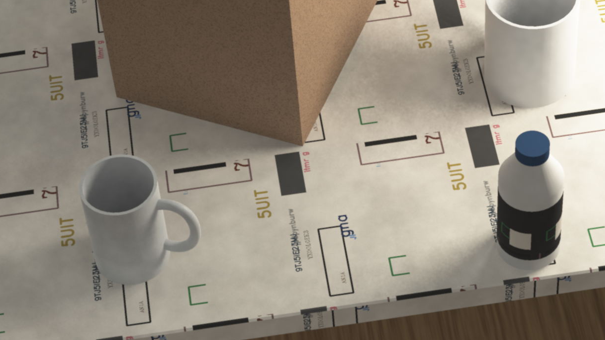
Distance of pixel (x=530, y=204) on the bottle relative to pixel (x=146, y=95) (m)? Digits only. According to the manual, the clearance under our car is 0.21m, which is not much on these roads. 0.43
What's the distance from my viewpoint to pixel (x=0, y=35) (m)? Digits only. 2.05
